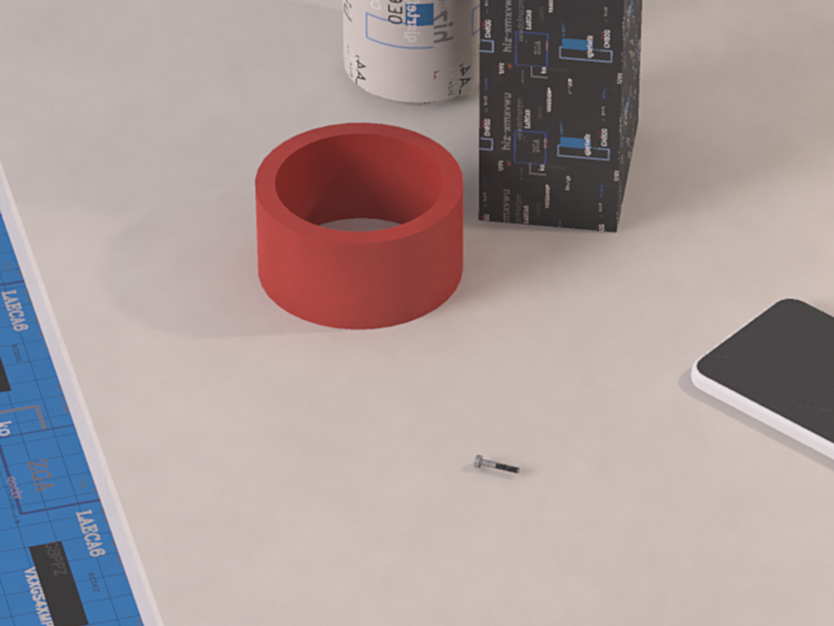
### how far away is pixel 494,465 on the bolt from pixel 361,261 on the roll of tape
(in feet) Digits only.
0.4

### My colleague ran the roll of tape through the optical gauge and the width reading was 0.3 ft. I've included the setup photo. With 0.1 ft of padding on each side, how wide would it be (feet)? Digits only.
0.5

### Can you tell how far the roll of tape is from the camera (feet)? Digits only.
6.1

